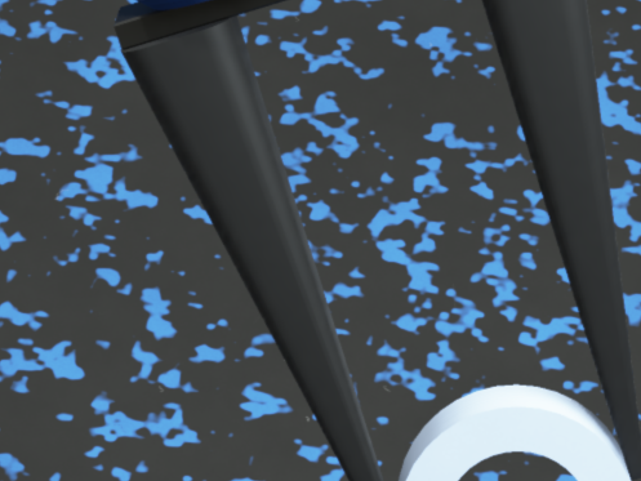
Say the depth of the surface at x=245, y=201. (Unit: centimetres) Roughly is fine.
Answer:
100cm.
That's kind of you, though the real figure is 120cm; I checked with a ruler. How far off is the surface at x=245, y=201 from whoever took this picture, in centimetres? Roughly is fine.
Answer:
120cm.
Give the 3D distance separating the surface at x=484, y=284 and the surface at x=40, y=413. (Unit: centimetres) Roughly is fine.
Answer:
18cm.
